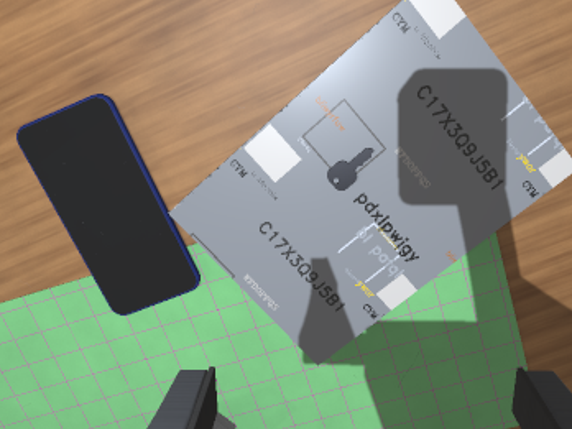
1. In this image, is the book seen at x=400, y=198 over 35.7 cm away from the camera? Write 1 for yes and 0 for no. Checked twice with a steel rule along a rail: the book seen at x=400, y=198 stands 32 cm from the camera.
0.
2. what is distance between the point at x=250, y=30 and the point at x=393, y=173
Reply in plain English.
Straight line: 11.2 cm.
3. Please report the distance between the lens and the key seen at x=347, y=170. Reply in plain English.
That's 31.6 cm.
